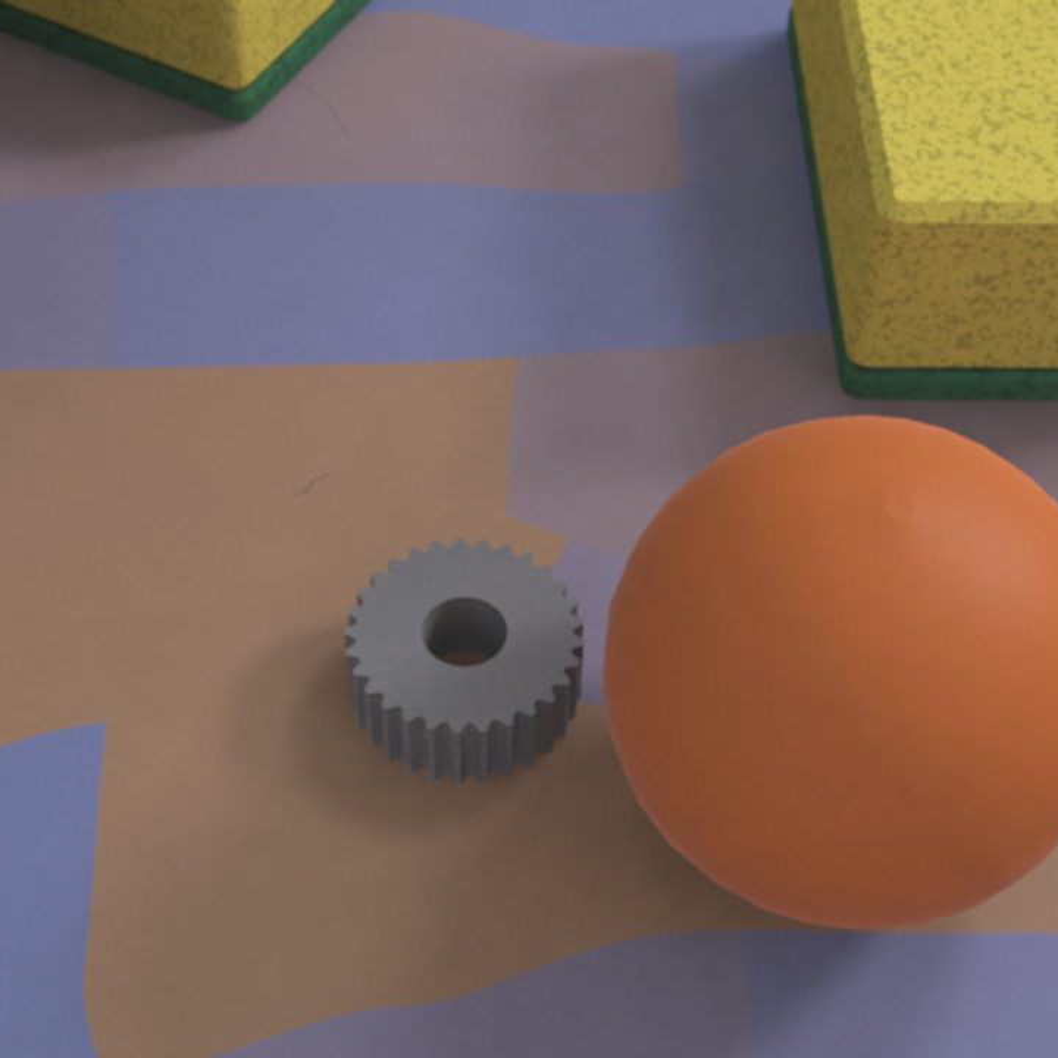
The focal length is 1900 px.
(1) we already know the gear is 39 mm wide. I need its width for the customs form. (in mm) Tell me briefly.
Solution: 39 mm wide.
